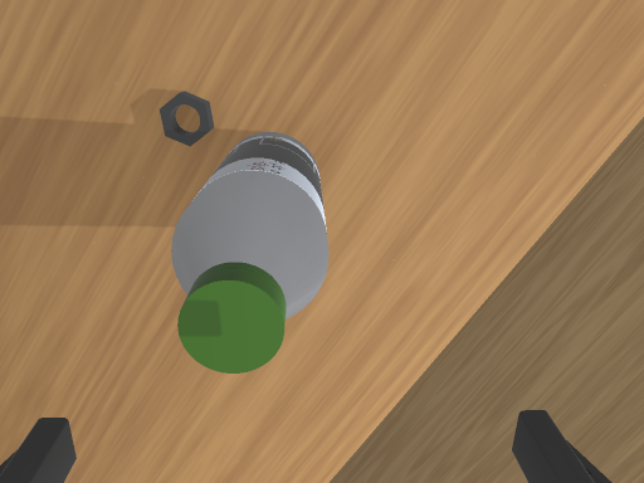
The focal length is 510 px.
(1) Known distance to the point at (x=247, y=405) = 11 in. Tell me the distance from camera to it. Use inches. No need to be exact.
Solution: 11 in
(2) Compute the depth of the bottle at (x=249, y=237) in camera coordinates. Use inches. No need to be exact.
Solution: about 5 in
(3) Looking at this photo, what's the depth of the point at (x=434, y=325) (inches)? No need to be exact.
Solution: about 10 in
